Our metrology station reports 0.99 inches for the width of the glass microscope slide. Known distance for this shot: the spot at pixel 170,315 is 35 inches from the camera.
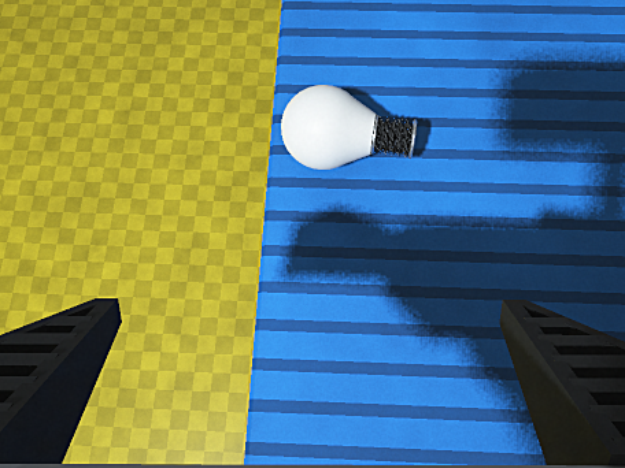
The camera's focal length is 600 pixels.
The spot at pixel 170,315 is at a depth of 35 inches.
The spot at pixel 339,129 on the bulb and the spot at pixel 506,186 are 2.6 inches apart.
